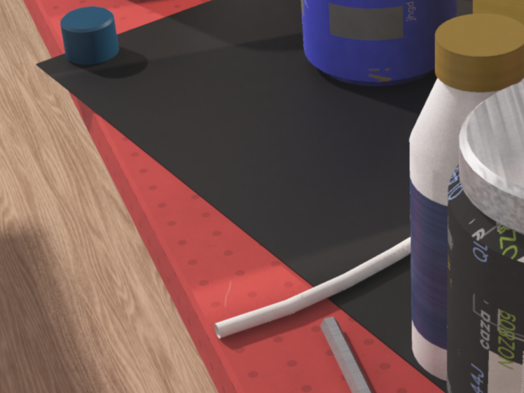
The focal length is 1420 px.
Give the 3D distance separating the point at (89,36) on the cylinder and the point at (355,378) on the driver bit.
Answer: ~11.5 inches.
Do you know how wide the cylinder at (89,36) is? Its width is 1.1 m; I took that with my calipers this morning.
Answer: 1.1 m can't be right. It looks like about 1.1 inches.
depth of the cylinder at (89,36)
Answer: ~28.9 inches.
